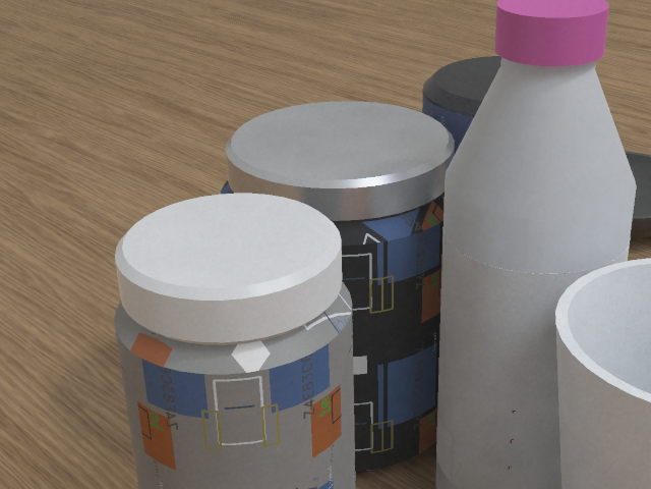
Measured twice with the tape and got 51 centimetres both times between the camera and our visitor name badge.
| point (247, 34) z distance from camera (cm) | 90 |
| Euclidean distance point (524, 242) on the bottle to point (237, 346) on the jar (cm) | 9 |
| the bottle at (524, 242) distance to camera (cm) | 27 |
